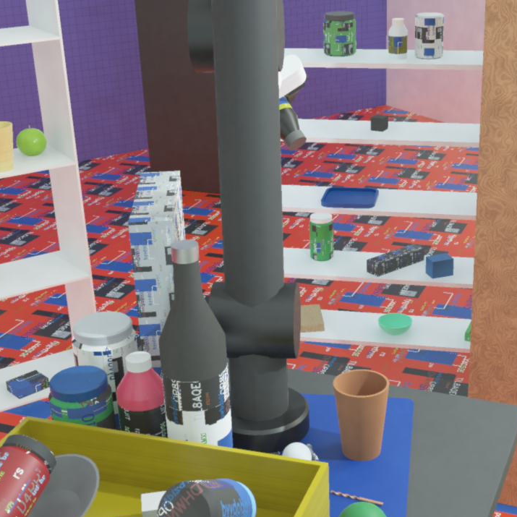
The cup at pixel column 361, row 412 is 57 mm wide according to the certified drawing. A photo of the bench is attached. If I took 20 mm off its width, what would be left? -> That would be 37 mm.
